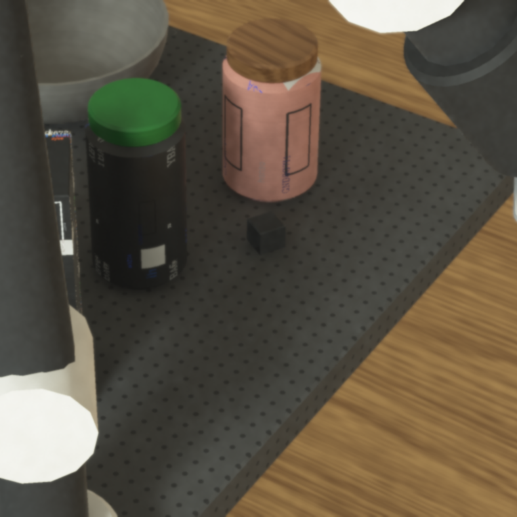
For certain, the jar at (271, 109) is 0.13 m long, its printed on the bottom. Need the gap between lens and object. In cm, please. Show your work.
Actual size = 13.0 cm (as stated)
Edges: (271, 18), (271, 201)
Size in pixels = 201 - 18 = 183 px
Focal length ≈ 1910 px
Distance = focal length · actual size / size in pixels = 1910 · 13.0 / 183 = 135.7 cm
